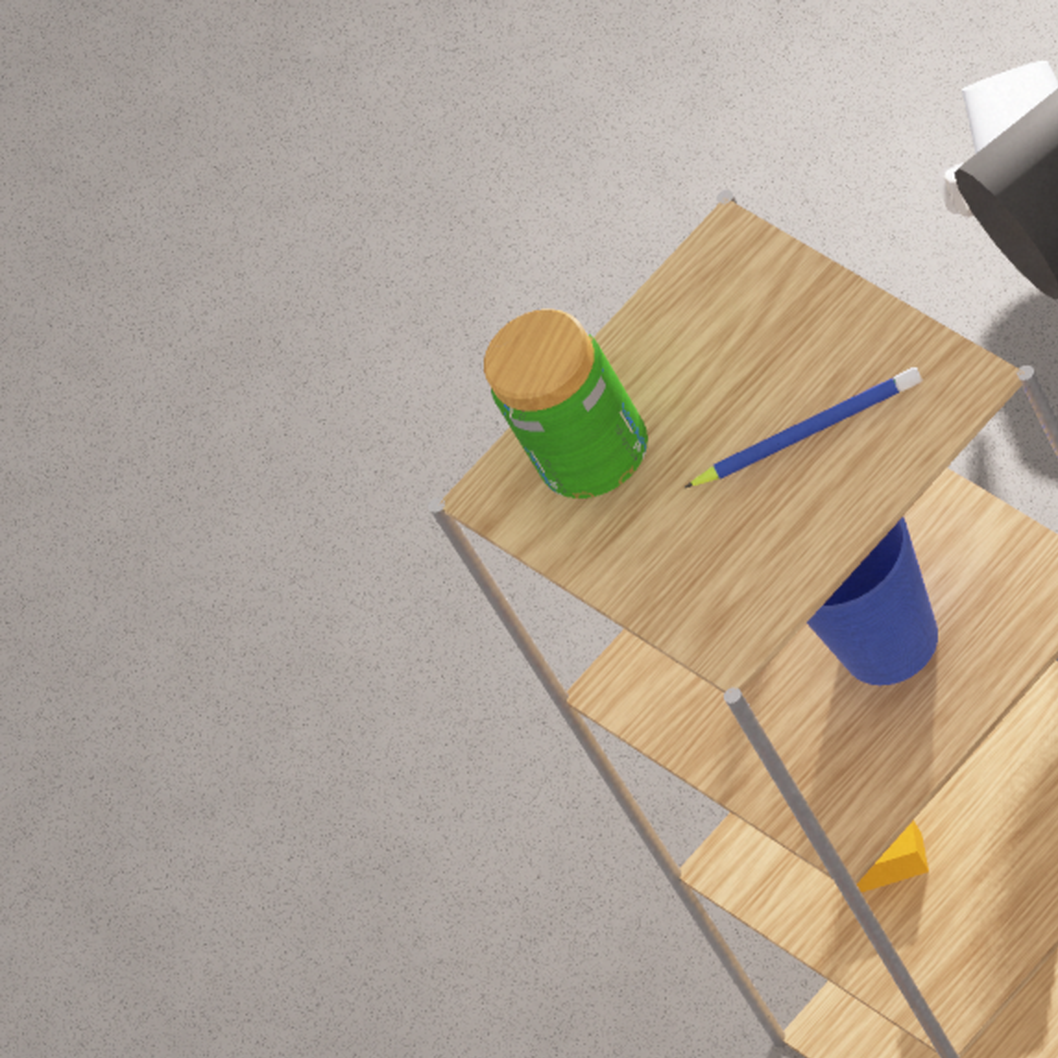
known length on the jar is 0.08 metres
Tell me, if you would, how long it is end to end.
0.08 metres.

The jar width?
0.05 metres.

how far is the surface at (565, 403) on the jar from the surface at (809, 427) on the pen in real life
0.1 metres.

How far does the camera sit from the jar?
2.54 metres.

